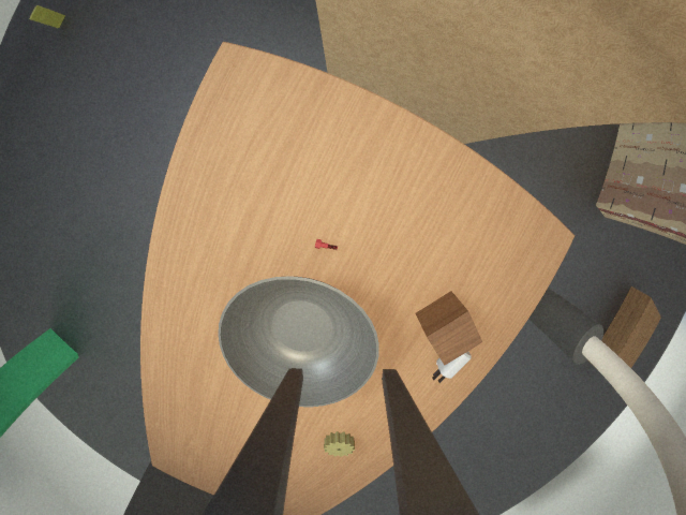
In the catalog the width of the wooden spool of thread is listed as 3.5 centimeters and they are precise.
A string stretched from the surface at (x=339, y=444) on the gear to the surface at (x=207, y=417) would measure 25.1 centimeters.
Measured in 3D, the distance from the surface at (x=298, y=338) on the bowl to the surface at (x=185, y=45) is 132.8 centimeters.
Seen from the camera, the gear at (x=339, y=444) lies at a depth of 38.2 centimeters.
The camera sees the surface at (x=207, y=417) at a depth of 40.2 centimeters.
